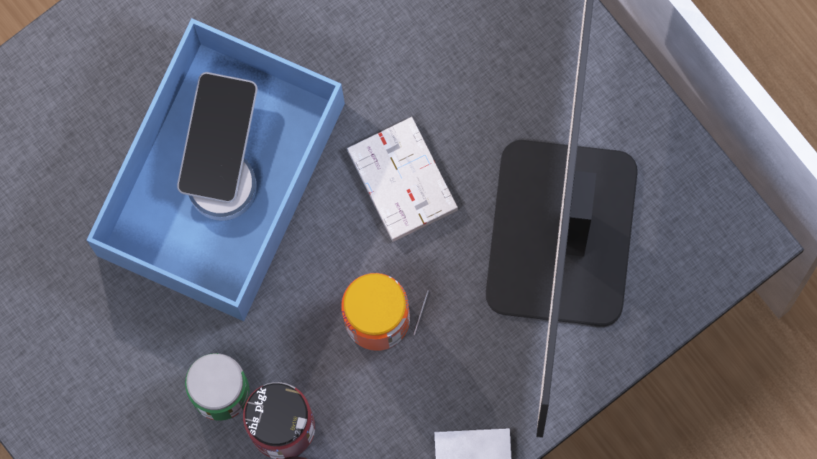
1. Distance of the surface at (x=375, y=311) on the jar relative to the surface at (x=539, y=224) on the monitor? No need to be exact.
26 cm
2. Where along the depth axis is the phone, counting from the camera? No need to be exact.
433 cm.
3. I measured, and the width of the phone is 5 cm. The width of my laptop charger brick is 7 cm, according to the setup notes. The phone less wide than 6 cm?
yes
